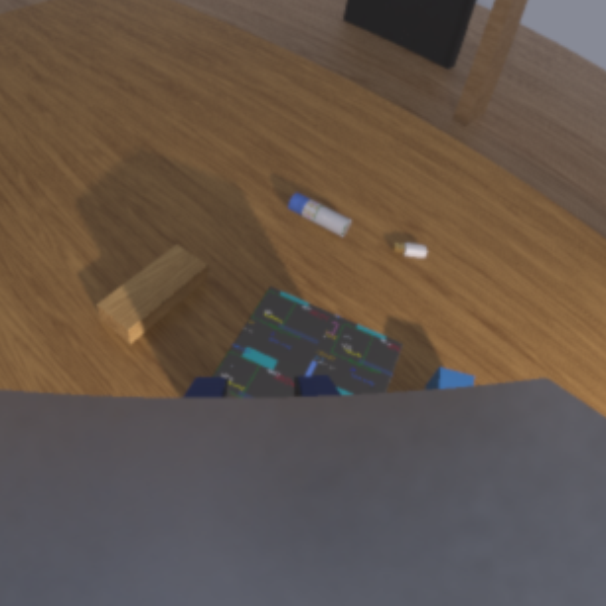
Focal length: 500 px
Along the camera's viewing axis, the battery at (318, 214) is 536 millimeters out.
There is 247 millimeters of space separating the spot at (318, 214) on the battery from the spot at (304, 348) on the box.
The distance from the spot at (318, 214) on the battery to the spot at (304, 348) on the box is 247 millimeters.
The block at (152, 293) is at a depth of 429 millimeters.
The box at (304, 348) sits 329 millimeters from the camera.
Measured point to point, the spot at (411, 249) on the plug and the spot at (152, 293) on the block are 282 millimeters apart.
